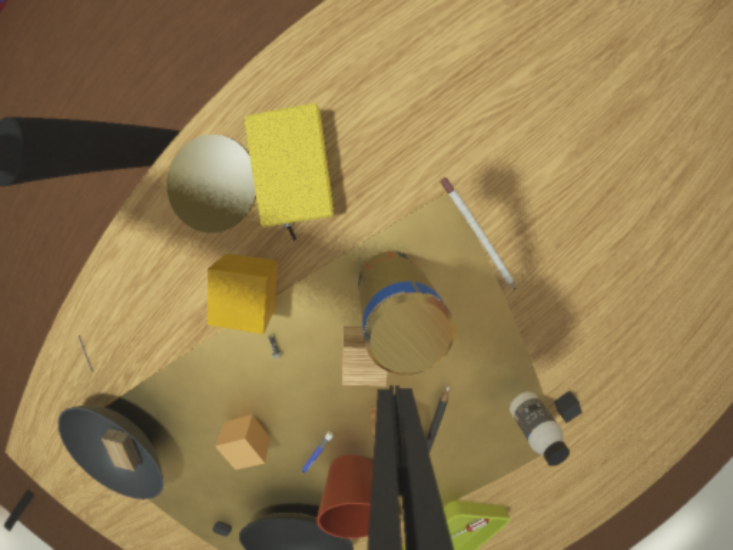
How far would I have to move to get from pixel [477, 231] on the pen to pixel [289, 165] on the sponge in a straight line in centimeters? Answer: 19 cm
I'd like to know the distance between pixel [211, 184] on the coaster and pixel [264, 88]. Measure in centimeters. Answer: 10.6 cm
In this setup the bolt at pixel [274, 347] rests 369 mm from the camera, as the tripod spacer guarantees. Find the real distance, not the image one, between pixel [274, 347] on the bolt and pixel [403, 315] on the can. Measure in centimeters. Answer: 18.7 cm
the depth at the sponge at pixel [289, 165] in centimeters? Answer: 28.4 cm
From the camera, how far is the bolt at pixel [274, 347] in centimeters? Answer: 36.9 cm
